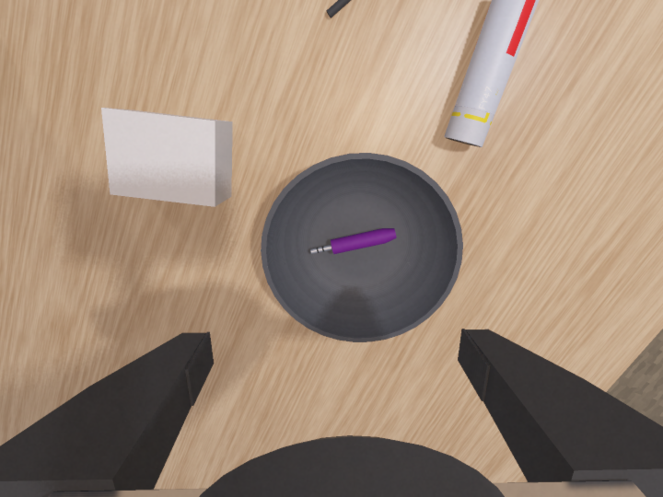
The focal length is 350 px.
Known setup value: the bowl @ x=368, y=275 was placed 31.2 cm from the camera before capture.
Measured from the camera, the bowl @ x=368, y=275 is 31.2 cm away.
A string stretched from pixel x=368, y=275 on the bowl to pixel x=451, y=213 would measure 9.4 cm.
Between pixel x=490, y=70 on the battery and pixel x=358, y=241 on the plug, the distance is 15.1 cm.
